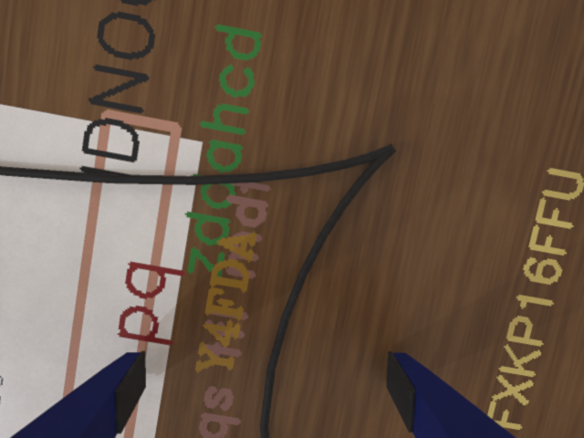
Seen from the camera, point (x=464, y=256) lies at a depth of 0.169 meters.
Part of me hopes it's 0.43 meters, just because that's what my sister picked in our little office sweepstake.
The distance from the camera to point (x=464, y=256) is 0.169 meters.
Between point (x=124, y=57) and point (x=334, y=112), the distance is 0.07 meters.
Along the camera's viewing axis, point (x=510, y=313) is 0.171 meters out.
